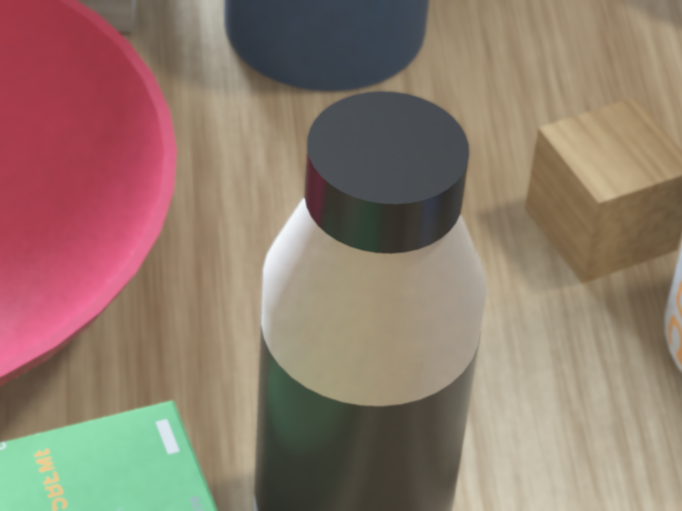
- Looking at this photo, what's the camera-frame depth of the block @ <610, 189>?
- 0.506 meters.
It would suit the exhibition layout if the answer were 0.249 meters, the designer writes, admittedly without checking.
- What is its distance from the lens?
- 0.506 meters.
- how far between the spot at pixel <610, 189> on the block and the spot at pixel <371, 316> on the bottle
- 0.136 meters.
